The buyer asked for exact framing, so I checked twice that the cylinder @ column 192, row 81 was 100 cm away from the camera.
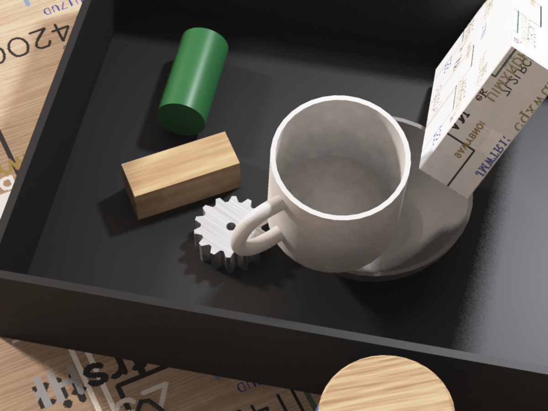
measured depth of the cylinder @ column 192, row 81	100 cm
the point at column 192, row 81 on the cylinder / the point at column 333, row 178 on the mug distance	12 cm
